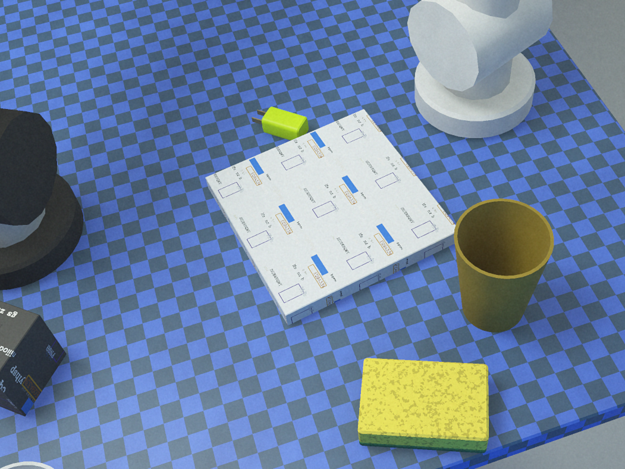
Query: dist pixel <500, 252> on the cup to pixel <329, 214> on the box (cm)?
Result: 18.1cm.
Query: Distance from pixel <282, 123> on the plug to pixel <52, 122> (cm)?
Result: 28.1cm.
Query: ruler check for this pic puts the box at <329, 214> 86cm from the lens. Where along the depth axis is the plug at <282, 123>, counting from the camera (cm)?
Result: 93.8cm.
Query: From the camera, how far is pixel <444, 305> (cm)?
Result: 80.7cm.
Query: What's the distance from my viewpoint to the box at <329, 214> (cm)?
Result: 86cm.
